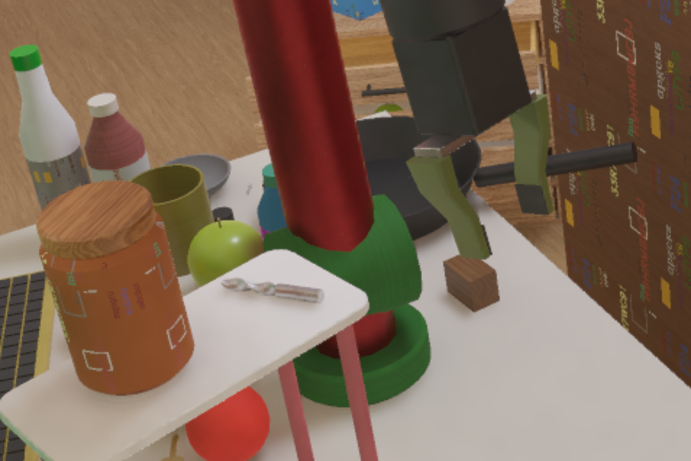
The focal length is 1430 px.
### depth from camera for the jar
813 millimetres

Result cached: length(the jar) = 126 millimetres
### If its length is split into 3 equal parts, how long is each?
42 millimetres

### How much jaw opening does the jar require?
71 millimetres

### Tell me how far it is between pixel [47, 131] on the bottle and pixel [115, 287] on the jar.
734 millimetres

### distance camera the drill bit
917 millimetres

